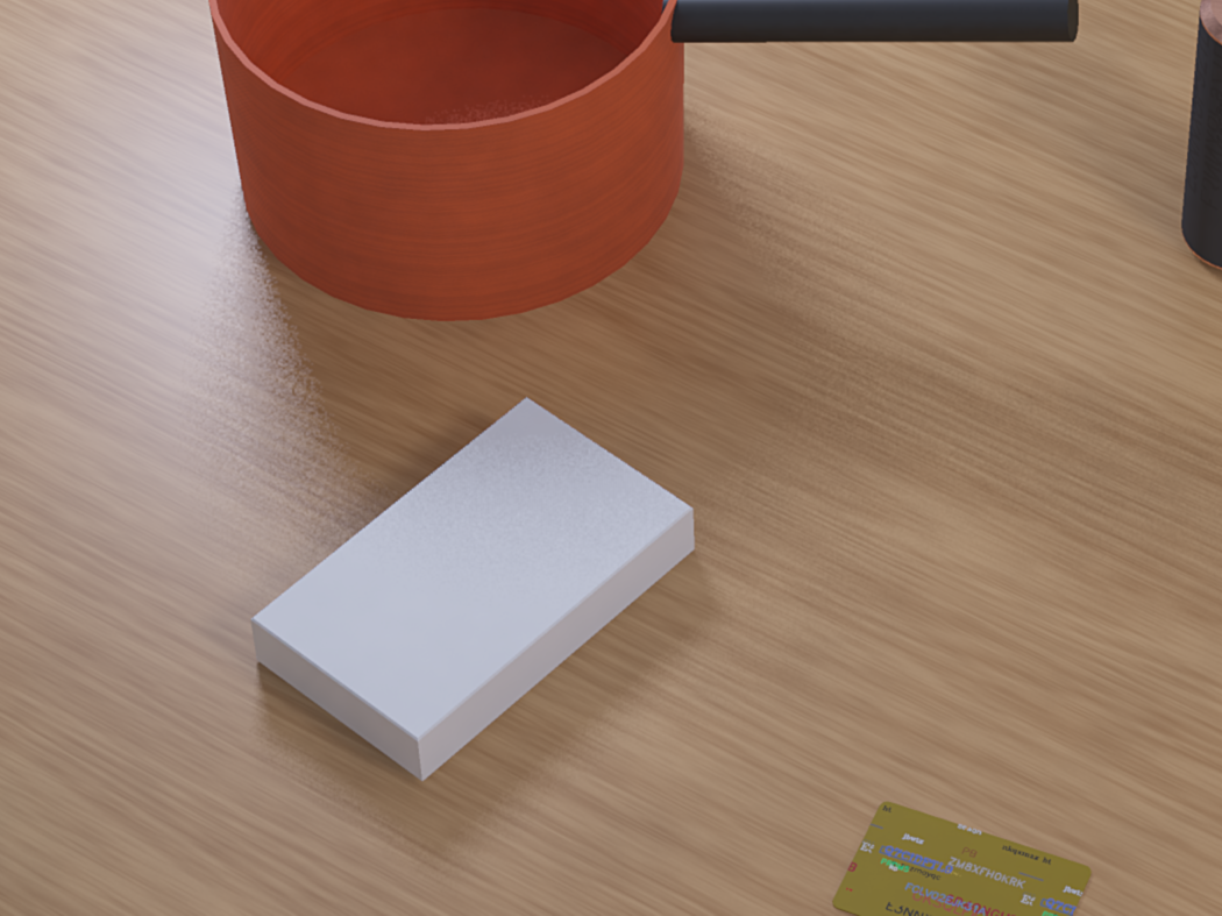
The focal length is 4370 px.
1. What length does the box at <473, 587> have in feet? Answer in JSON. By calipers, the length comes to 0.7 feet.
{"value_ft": 0.7}
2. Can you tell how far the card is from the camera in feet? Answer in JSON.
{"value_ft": 7.3}
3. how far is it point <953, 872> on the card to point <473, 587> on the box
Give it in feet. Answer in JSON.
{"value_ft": 1}
